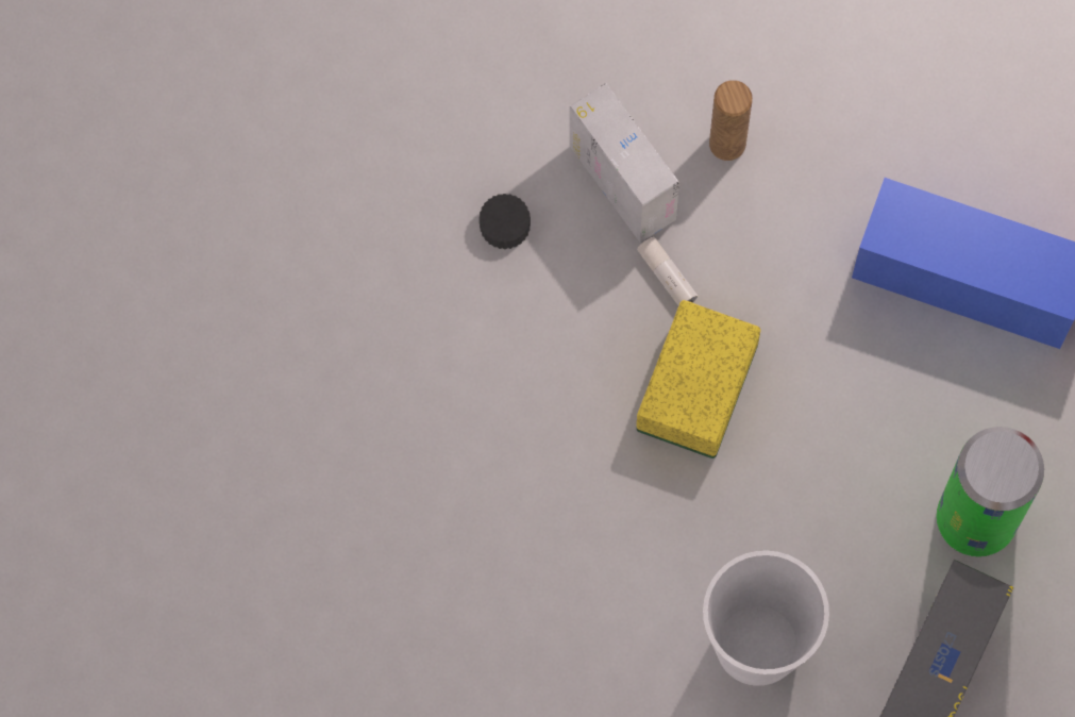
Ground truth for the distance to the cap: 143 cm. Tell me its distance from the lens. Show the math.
Distance from the camera ~ 143.0 cm, as given
There's nothing to calculate: the depth is 143.0 cm.
